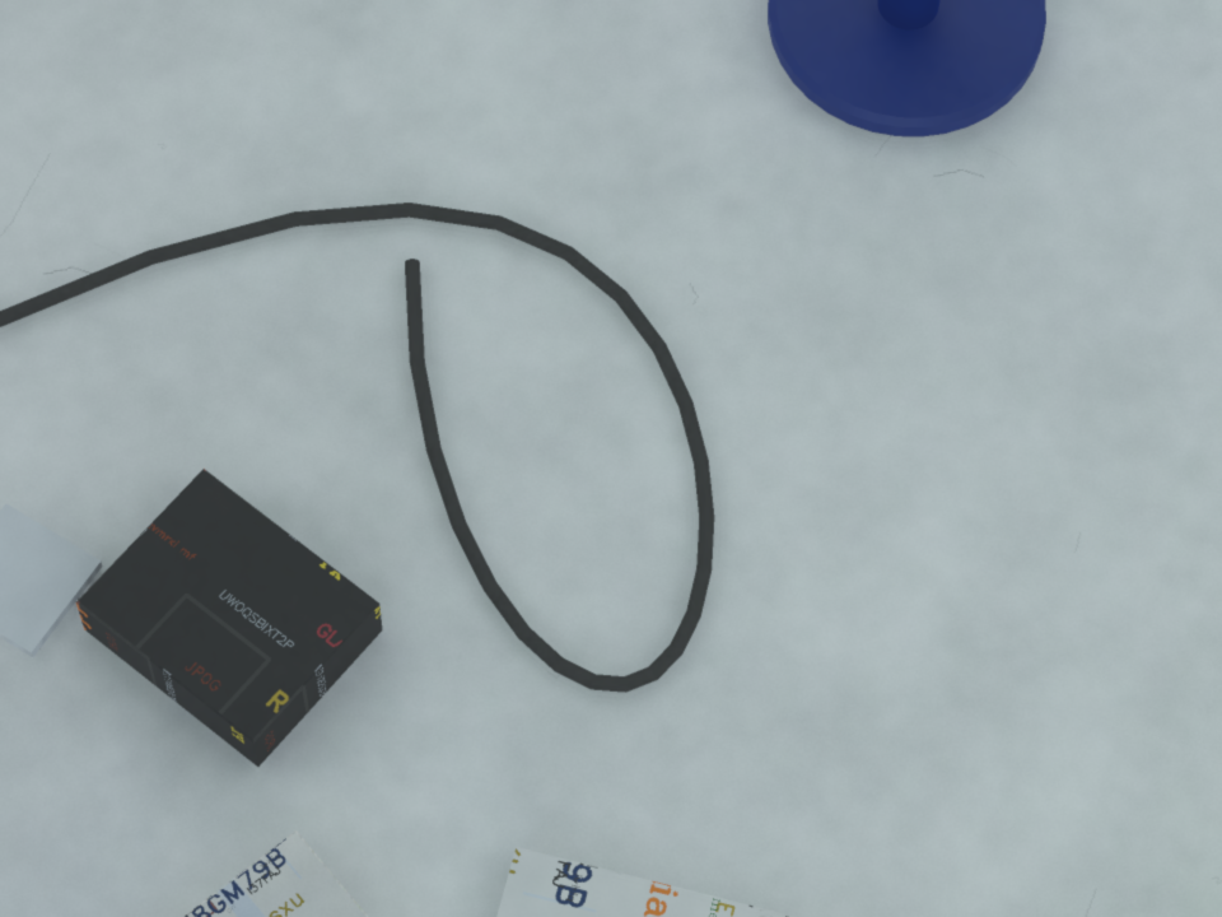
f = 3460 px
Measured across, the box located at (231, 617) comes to 0.1m.
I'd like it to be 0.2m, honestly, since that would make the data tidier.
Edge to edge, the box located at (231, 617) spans 0.1m.
